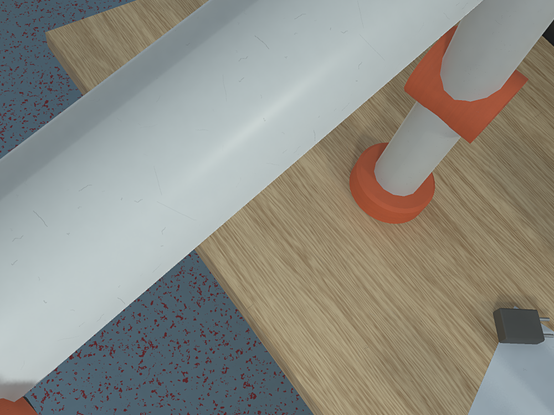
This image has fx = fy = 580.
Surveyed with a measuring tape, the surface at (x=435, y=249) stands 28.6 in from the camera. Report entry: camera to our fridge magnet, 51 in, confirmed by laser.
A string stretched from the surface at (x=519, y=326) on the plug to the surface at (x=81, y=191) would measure 25.1 in.
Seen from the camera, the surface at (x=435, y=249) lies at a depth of 28.6 in.
